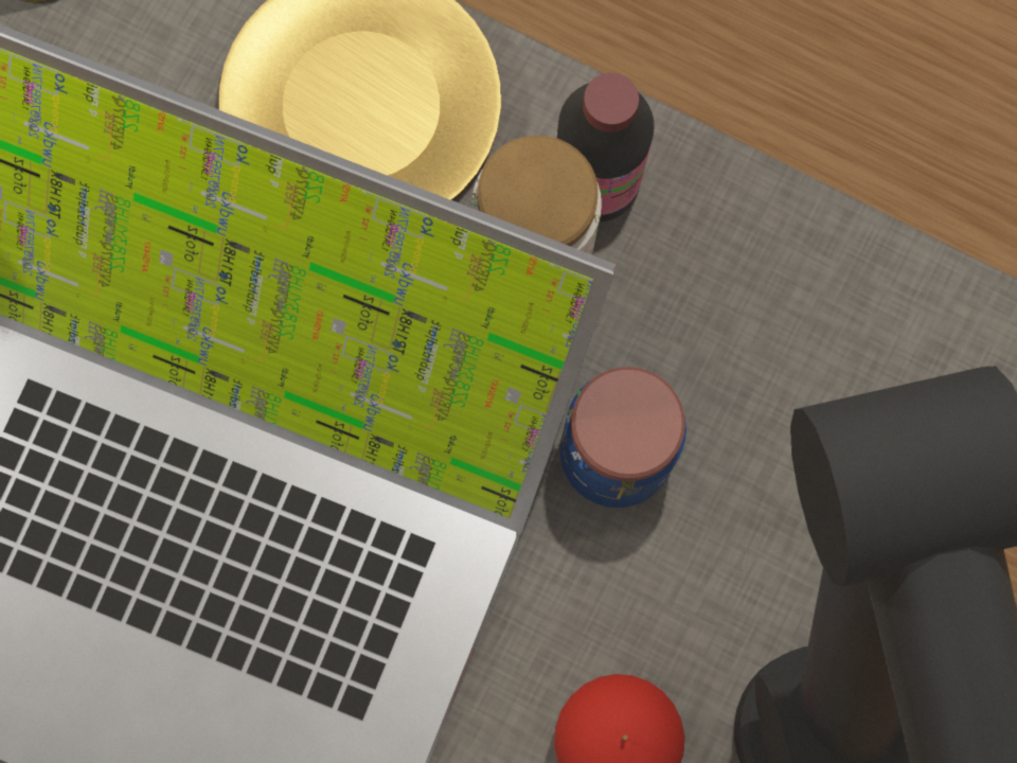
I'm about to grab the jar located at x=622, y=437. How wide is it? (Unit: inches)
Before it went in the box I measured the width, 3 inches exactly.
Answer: 3 inches.
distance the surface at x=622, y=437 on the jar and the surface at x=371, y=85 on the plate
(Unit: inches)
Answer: About 13.7 inches.
